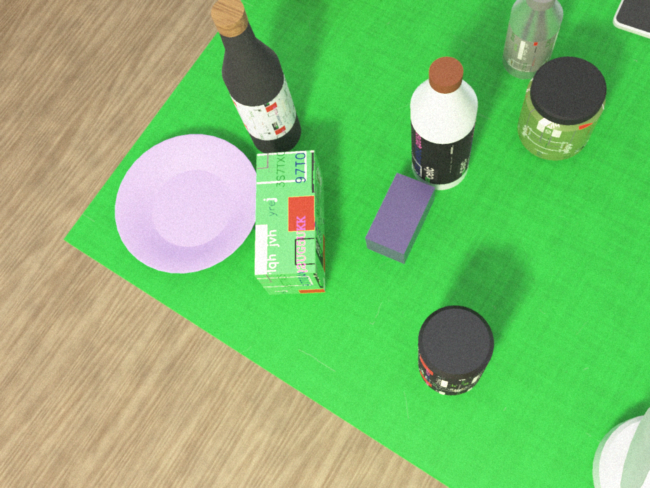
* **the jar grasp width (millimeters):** 77
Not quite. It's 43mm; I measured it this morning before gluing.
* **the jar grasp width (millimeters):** 43
